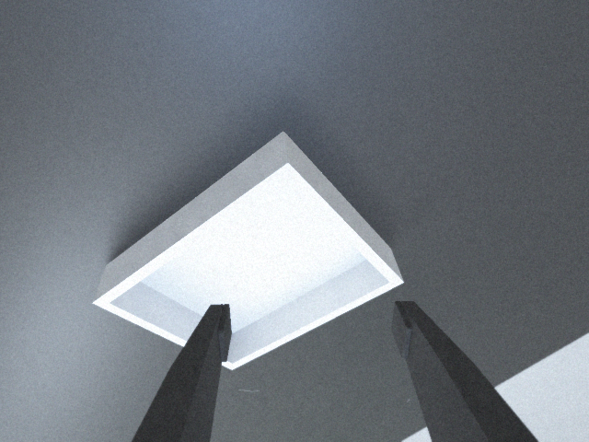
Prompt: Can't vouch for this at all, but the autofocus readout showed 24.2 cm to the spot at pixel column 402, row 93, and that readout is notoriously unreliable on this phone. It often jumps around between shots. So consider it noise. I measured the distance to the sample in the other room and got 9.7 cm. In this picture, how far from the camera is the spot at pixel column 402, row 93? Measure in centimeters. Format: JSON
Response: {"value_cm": 15.1}

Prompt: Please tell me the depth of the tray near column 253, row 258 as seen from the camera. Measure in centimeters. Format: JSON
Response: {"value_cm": 20}

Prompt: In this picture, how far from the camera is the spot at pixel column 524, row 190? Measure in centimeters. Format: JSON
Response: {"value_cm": 19}

